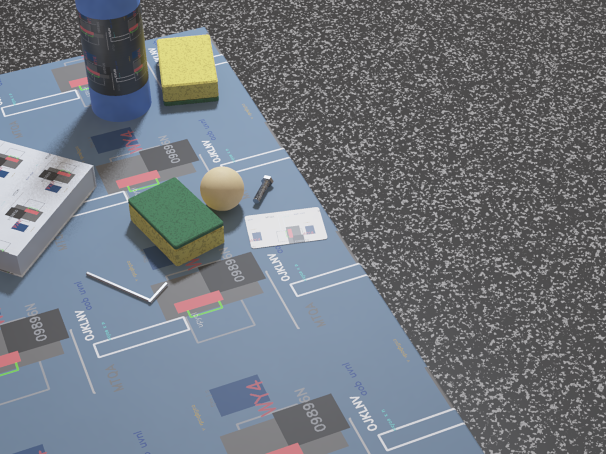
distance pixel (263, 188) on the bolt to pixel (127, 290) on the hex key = 8.3 inches
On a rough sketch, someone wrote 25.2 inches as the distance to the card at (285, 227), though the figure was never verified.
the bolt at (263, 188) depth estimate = 53.7 inches
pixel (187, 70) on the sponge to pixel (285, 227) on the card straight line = 11.5 inches
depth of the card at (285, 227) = 52.2 inches
